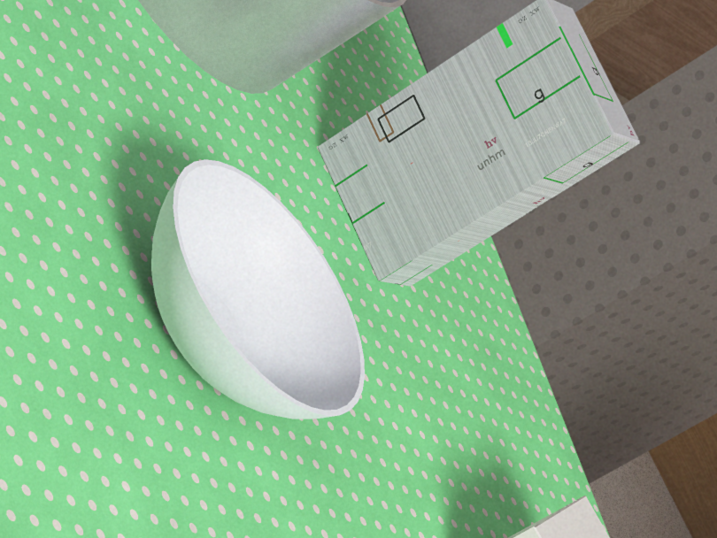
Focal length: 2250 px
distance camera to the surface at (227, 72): 124 cm.
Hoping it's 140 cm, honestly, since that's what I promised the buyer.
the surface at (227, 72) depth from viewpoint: 124 cm.
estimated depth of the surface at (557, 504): 132.3 cm.
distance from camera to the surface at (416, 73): 150.5 cm.
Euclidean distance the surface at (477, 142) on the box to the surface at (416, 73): 25.9 cm.
